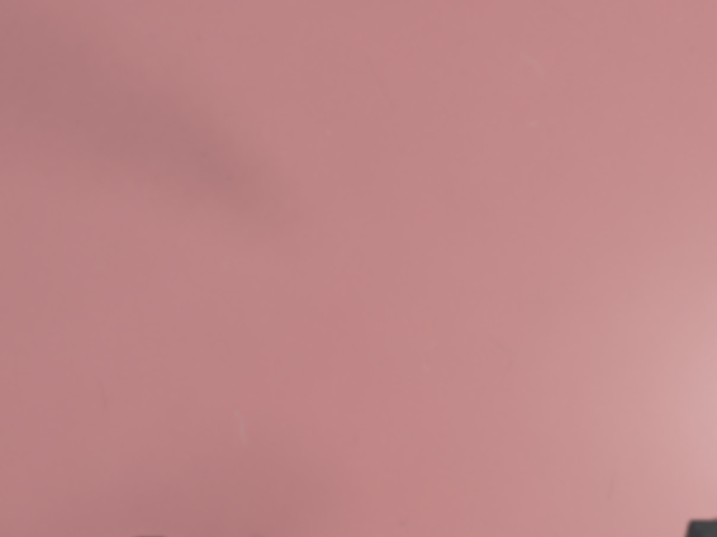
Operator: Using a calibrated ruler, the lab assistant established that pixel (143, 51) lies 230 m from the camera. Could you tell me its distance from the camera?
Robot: That 230 m doesn't fit this picture. I'd estimate 231 mm.
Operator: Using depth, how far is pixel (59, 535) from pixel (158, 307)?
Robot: 71 mm
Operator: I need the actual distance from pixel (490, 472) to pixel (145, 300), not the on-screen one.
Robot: 115 mm
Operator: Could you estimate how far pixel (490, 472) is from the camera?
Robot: 215 mm
